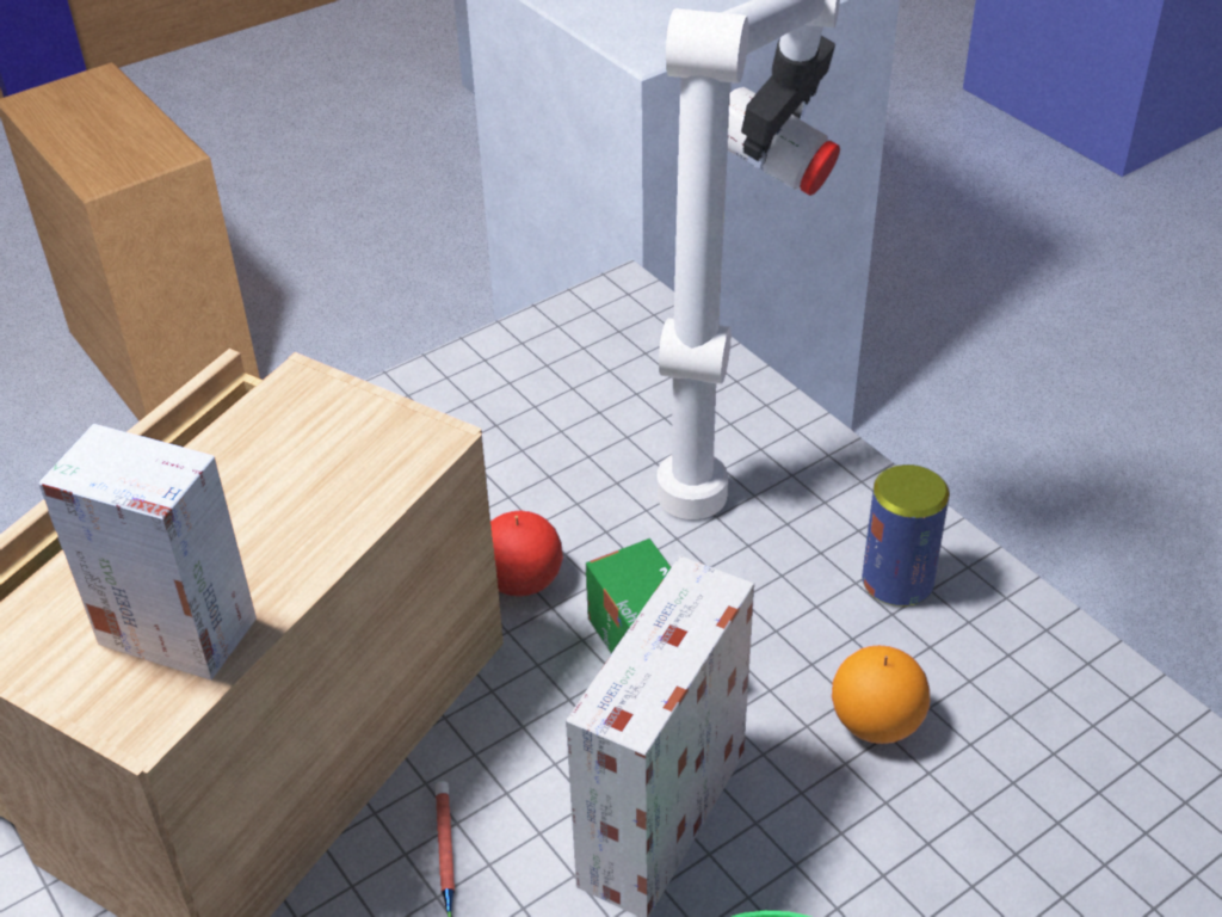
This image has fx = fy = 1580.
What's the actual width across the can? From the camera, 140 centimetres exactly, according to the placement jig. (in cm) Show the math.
Distance from the camera ≈ 140.0 cm (given)
Edges: (868, 529), (940, 541)
Size in the image = √((940 − 868)² + (541 − 529)²) = 73 px
Physical size = distance from the camera × size in the image ÷ focal length = 140.0 × 73 ÷ 1580 = 6.5 cm
